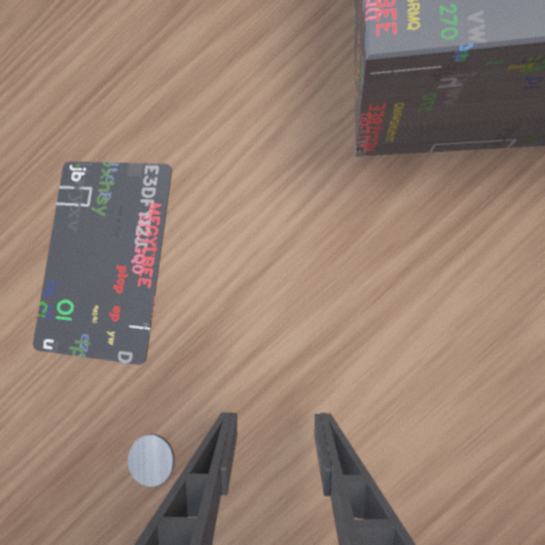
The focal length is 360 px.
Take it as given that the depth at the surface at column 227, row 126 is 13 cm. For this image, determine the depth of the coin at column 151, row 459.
11.8 cm
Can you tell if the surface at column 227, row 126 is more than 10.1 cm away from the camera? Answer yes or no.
yes
